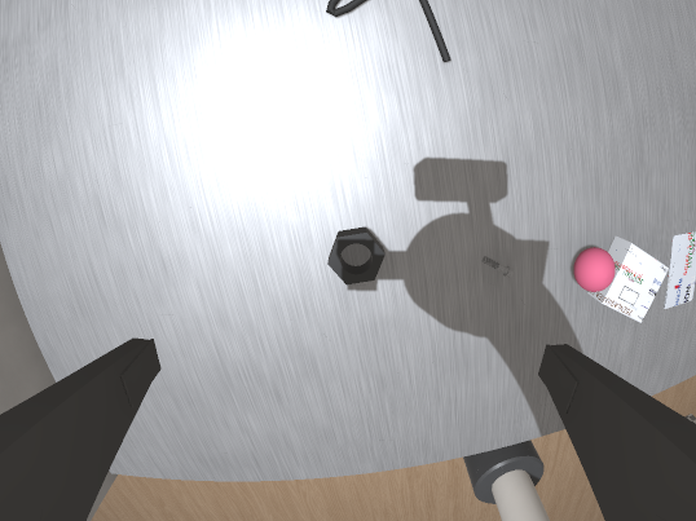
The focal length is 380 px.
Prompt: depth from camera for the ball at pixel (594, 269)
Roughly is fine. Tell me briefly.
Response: Looks like 0.27 m.

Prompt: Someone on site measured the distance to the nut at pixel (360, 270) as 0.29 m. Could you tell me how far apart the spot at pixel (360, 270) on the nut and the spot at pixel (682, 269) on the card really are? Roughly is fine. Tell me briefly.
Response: I get 0.35 m.

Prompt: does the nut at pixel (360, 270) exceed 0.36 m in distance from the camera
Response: No.

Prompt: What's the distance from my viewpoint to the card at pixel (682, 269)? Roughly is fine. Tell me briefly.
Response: The camera is 0.3 m from the card at pixel (682, 269).

